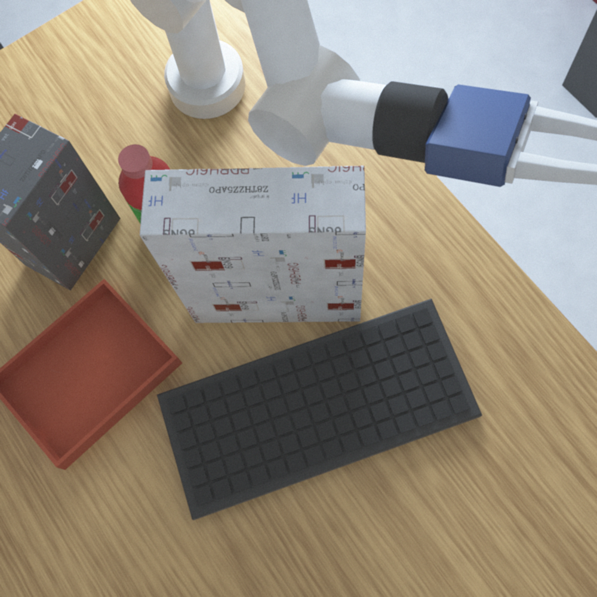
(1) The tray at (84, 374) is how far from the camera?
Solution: 0.78 m
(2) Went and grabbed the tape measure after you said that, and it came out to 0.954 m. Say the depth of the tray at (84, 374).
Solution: 0.954 m
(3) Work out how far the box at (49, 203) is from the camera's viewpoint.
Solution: 0.859 m
